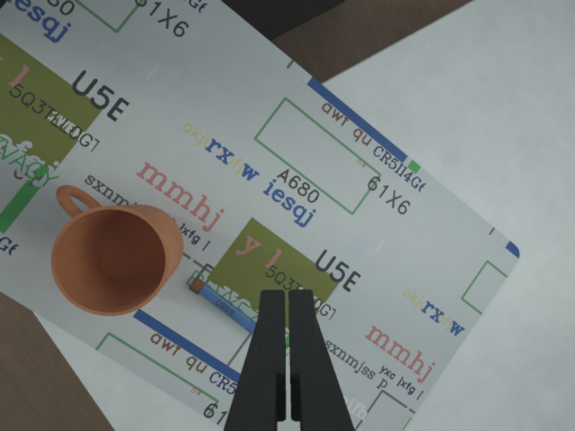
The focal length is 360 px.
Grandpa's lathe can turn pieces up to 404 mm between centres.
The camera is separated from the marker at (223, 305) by 398 mm.
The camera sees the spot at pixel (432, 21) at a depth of 1320 mm.
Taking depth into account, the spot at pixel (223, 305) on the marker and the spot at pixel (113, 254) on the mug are 129 mm apart.
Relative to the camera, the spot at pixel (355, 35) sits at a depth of 1277 mm.
